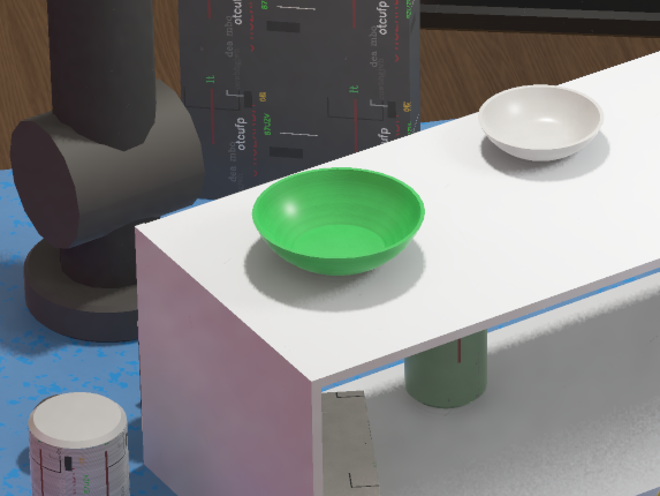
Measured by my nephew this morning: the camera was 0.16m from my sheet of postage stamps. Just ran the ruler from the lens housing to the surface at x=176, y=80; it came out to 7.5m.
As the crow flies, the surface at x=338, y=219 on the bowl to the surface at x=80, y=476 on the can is 0.3m.
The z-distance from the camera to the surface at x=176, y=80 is 7.5m.
